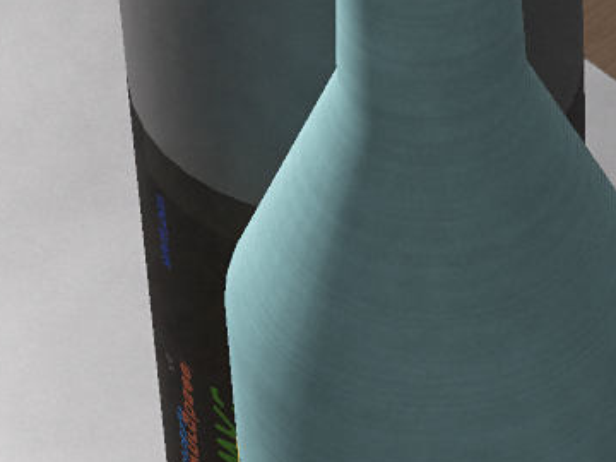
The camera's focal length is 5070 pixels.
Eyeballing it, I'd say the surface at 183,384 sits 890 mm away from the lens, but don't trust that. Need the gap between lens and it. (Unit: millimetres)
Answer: 1006
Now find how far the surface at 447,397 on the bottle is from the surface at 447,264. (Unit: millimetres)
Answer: 24
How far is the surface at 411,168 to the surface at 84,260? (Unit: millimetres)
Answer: 323
